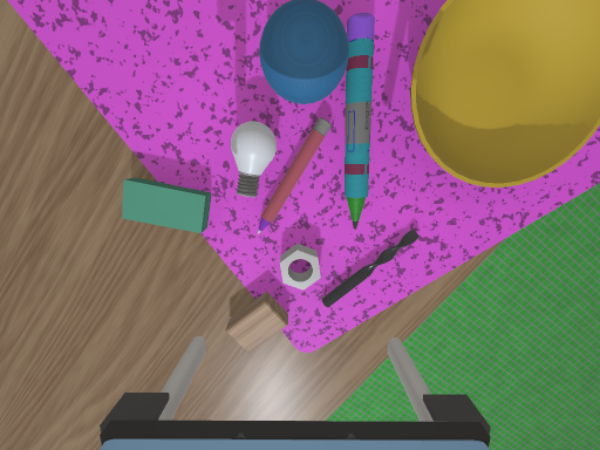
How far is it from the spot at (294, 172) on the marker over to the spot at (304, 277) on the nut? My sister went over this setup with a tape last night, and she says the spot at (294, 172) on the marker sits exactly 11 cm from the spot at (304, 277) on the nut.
11 cm
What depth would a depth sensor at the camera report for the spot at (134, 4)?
22.8 cm
